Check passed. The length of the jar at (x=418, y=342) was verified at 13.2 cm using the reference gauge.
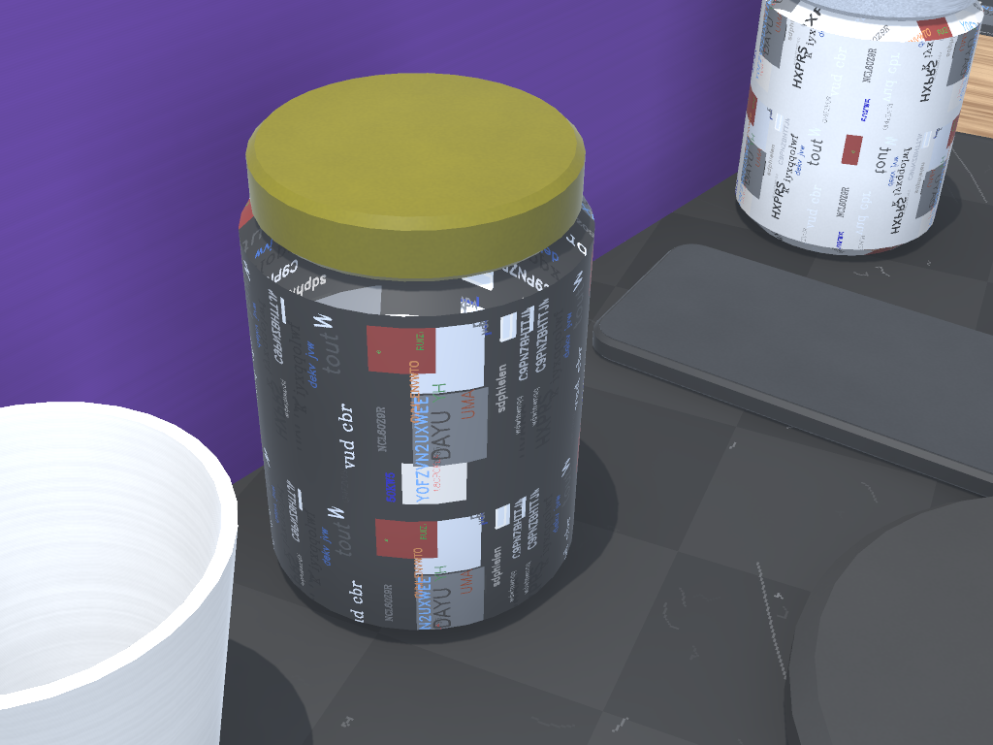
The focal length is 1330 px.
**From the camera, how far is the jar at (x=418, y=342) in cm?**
The depth is 27.1 centimetres.

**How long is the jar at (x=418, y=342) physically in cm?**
13.2 centimetres end to end.

